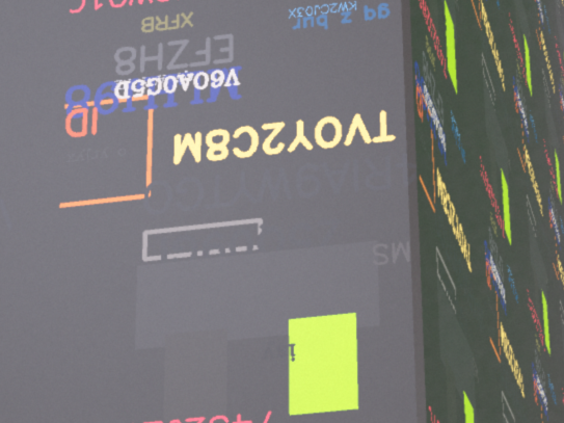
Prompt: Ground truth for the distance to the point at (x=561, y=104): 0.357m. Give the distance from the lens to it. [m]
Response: 0.357

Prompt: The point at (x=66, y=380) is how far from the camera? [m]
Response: 0.161

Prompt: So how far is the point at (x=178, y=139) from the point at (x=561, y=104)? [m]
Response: 0.2

